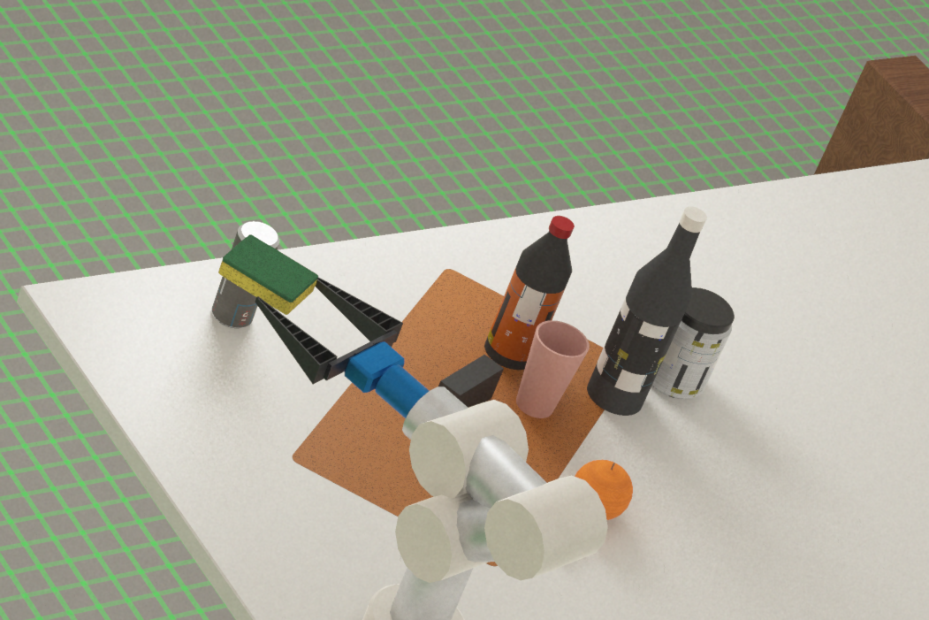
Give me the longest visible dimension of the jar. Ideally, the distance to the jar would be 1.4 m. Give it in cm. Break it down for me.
Distance: about 403.1 cm
Edge pixels: (675, 397), (718, 295)
Apparent size = sqrt((718 - 675)^2 + (397 - 295)^2) = 111 px
Focal length: about 3120 px
True size = distance * apparent size / focal length = 403.1 * 111 / 3120 = 14.3 cm
